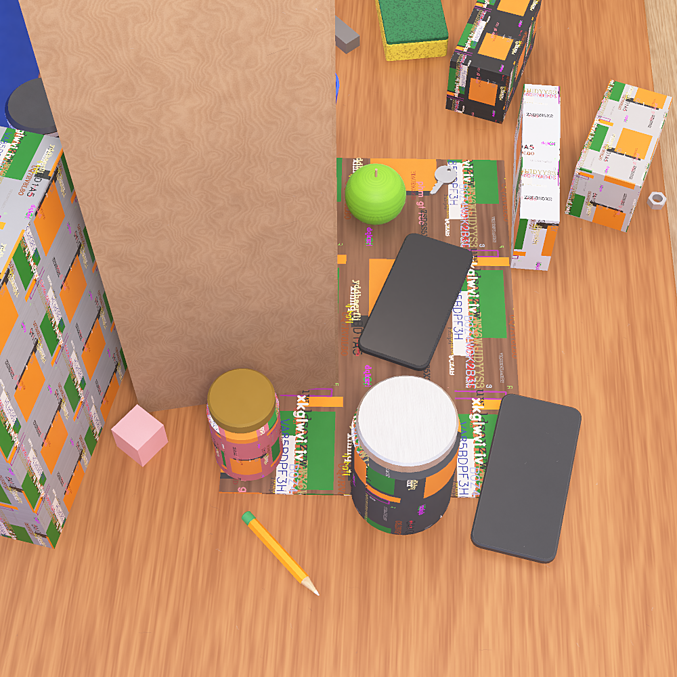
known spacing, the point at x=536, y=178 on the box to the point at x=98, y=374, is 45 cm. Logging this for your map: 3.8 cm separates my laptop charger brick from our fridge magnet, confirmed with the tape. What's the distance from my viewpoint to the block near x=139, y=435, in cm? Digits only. 108.6
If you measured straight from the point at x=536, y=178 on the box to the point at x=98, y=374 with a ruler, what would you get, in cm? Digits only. 45
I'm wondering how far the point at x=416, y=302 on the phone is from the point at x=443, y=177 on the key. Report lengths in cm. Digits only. 16.2
